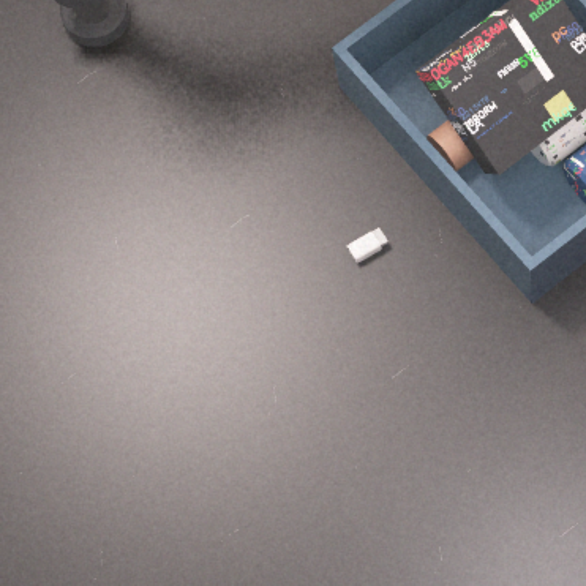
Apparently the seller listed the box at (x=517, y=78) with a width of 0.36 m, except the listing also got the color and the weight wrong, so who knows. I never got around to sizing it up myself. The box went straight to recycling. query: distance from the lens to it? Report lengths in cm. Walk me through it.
Physical span ≈ 20.4 cm
Edge pixels: (453, 125), (581, 30)
Span in pixels = √((581 - 453)² + (125 - 30)²) = 159 px
Focal length ≈ 2720 px
Distance = focal length × physical span / span in pixels = 2720 × 20.4 / 159 = 349.0 cm
